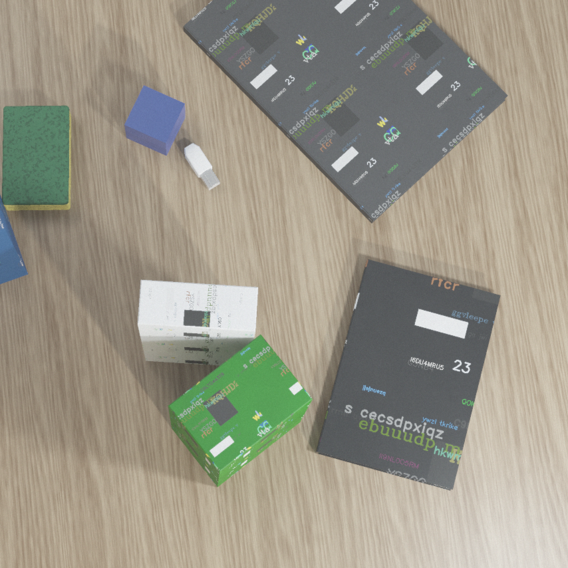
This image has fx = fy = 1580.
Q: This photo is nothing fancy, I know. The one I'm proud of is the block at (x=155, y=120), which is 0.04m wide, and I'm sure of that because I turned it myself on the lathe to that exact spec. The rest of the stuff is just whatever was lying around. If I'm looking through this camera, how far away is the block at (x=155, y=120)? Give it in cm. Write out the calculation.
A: True size ≈ 4.0 cm (your figure)
Edge pixels: (131, 109), (178, 131)
Apparent size = √((178 - 131)² + (131 - 109)²) = 52 px
Distance = focal length · true size / apparent size = 1580 · 4.0 / 52 = 121.5 cm
